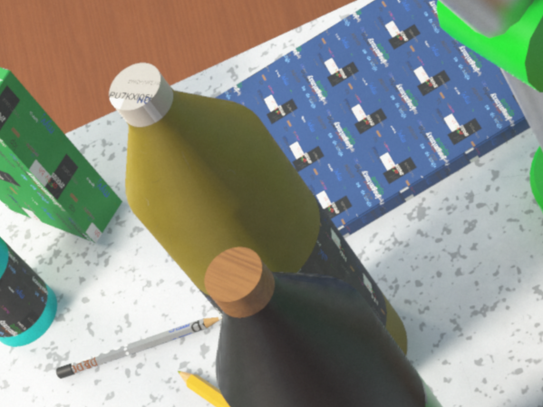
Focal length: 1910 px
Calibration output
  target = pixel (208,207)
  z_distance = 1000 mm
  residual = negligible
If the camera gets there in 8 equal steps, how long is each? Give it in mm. 125 millimetres.
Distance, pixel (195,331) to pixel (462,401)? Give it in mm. About 196 millimetres.
